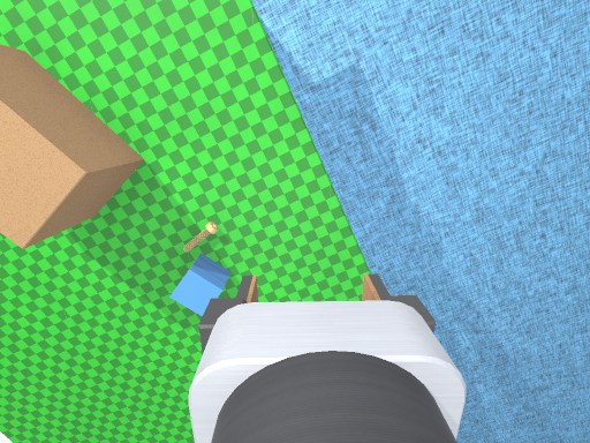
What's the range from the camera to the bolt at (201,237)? 301 millimetres
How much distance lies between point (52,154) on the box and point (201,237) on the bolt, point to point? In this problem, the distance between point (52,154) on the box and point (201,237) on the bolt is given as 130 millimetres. 130 millimetres
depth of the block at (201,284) 268 millimetres
